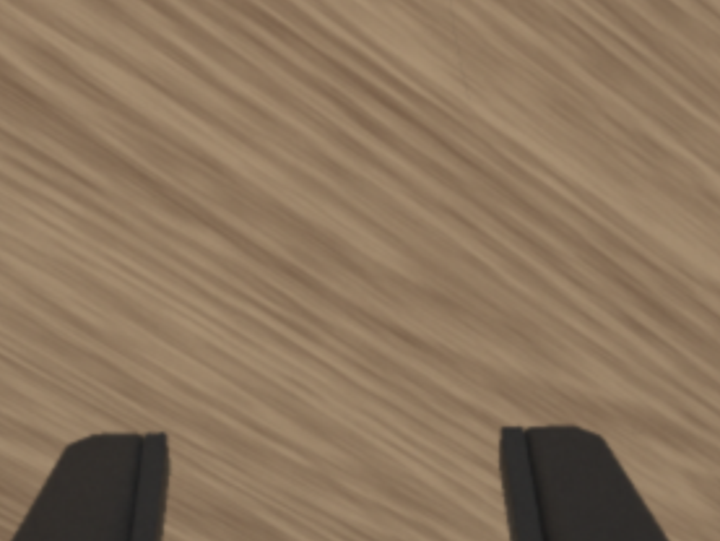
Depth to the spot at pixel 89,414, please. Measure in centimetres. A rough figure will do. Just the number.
49

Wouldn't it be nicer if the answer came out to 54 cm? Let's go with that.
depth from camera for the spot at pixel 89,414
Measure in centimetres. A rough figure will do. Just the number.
49

